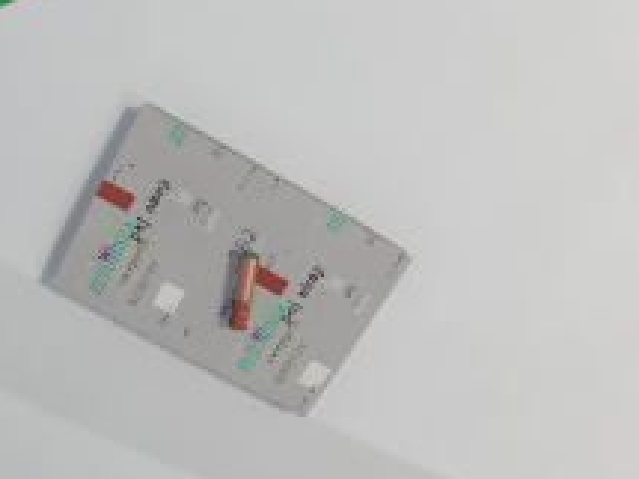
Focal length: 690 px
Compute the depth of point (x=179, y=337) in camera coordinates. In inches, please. 15.3 inches.
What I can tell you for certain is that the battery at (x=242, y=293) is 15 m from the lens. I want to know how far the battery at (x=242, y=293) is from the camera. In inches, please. I think there's been a mix-up: it looks like 14.8 inches, not 15 m.
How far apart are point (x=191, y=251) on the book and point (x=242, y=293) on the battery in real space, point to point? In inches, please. 1.4 inches.
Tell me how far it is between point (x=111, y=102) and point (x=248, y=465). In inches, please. 9.7 inches.
